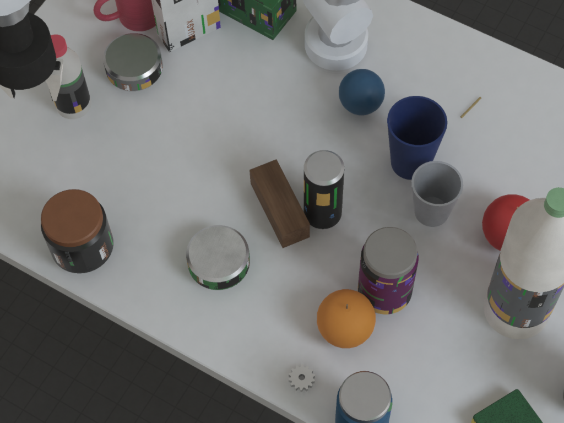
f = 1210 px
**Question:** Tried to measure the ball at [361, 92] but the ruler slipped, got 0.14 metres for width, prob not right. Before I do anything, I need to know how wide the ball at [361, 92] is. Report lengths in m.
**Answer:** Somewhere near 0.06 metres.

